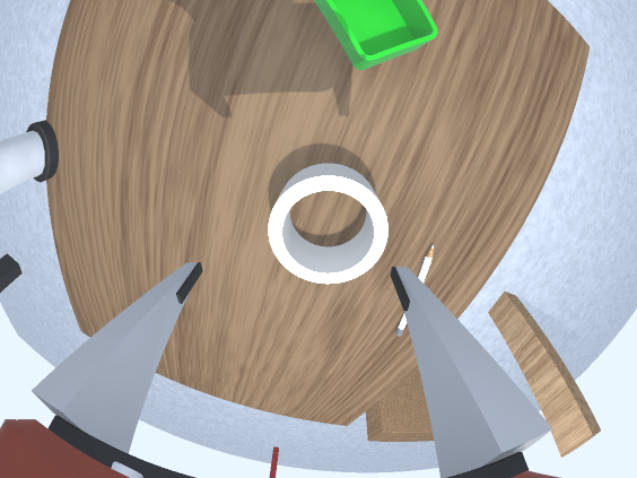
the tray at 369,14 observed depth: 16.6 cm.
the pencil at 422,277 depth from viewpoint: 28.1 cm.
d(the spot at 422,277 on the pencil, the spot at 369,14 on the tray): 27.4 cm.
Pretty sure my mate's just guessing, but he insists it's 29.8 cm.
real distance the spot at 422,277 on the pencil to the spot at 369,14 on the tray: 27.4 cm.
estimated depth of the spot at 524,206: 24.4 cm.
